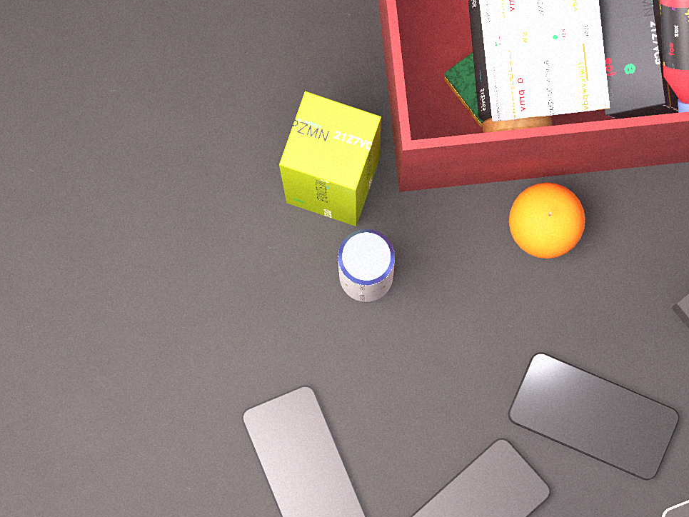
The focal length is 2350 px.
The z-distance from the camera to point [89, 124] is 7.7 ft.
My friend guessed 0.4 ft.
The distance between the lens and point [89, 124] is 7.7 ft.
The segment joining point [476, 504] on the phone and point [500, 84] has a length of 1.3 ft.
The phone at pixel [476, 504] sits 7.5 ft from the camera.
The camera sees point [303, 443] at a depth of 7.5 ft.
